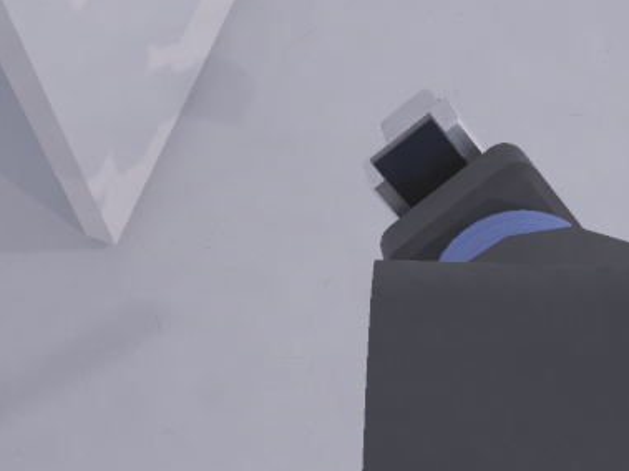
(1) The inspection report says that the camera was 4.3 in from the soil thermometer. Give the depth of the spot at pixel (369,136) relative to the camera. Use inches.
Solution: Around 25.3 in.
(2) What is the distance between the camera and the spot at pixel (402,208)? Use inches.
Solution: Around 16.6 in.
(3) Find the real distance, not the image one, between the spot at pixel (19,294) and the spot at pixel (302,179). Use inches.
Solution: Around 5.2 in.
